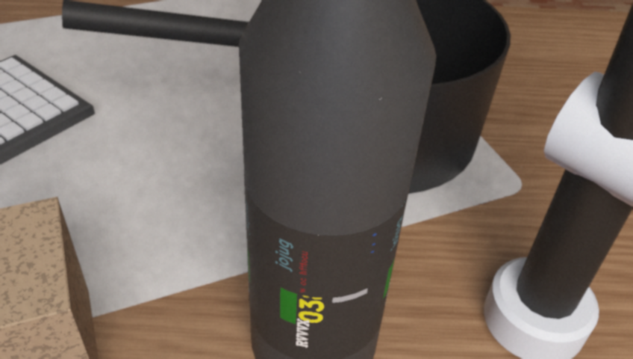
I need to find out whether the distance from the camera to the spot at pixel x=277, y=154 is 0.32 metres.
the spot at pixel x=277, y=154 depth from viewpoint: 0.28 metres
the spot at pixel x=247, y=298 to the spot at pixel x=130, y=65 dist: 0.33 metres
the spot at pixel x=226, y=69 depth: 0.67 metres
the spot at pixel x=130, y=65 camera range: 0.67 metres
